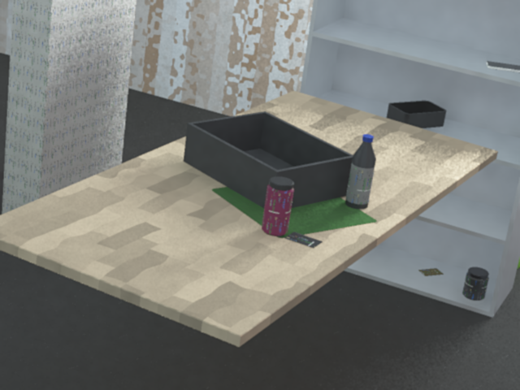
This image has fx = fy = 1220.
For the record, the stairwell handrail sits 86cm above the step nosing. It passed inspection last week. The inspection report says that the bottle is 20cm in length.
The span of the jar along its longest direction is 14cm.
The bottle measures 6cm across.
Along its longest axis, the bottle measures 20cm.
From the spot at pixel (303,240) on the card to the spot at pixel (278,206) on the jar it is 11cm.
